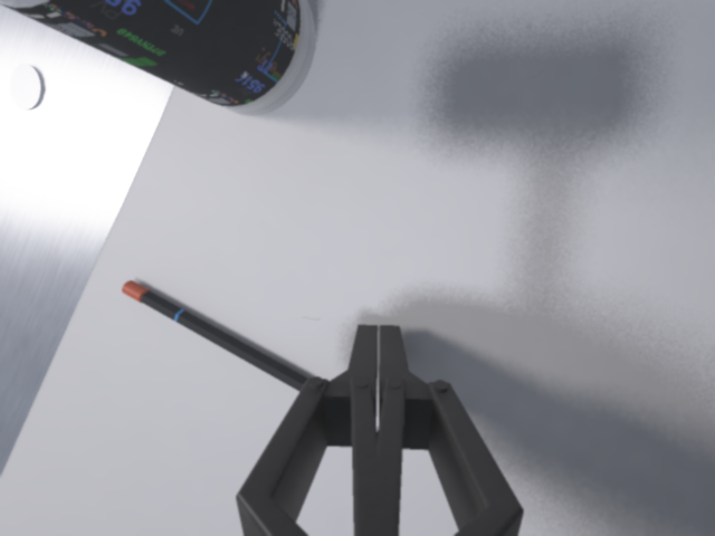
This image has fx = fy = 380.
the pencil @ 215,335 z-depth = 19 centimetres
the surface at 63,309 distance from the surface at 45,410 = 7 centimetres
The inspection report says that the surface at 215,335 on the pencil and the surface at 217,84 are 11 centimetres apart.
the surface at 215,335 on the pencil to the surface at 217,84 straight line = 11 centimetres
